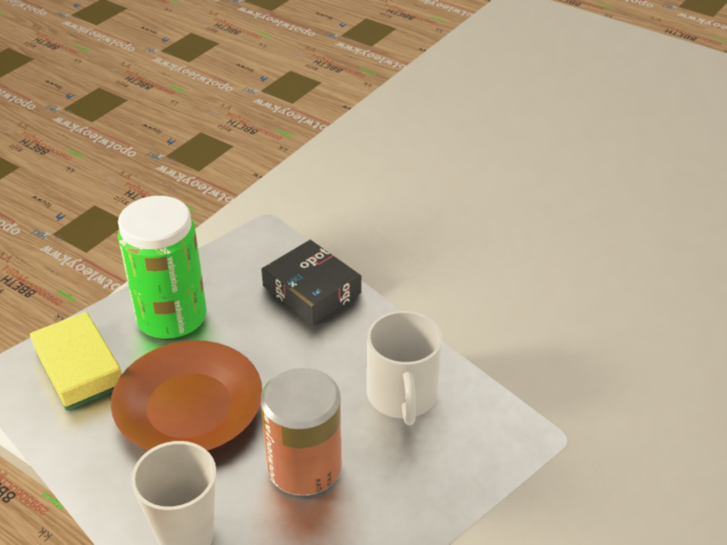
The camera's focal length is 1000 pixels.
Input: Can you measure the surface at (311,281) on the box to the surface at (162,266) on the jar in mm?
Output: 186 mm
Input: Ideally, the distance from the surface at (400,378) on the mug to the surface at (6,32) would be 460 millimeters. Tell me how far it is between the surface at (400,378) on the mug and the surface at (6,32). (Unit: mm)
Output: 2612 mm
